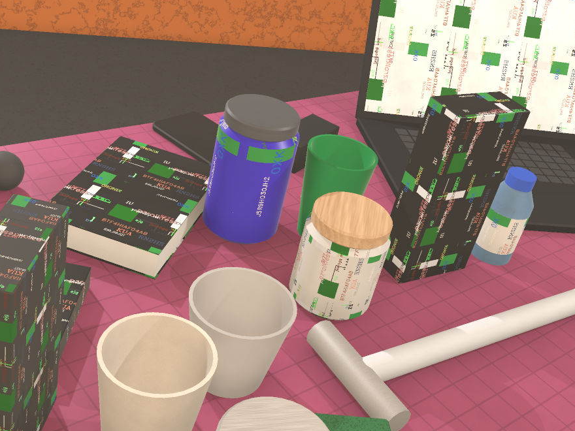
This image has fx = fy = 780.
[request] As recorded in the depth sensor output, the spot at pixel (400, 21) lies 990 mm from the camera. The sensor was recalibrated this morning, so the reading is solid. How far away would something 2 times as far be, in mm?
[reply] 1980 mm
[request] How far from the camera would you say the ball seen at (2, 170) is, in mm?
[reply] about 705 mm
